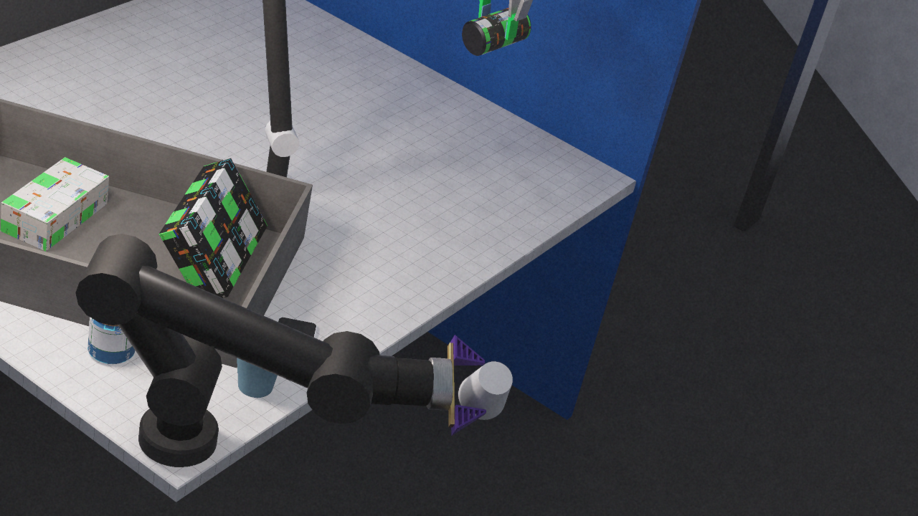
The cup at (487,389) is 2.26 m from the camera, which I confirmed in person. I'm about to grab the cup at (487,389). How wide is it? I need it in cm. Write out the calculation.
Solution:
Depth = 226.0 cm, as given
Opposite edges: (470, 375), (505, 402)
Span in pixels = √((505 − 470)² + (402 − 375)²) = 44 px
Focal length ≈ 1570 px
Real span = depth × span in pixels ÷ focal length = 226.0 × 44 ÷ 1570 = 6.3 cm
